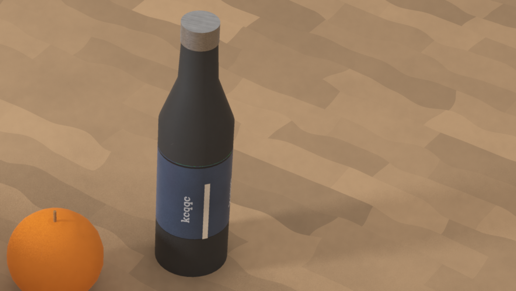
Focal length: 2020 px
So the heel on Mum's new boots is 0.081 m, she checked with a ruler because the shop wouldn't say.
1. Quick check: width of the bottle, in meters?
0.06 m.
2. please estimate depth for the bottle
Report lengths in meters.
1.57 m.
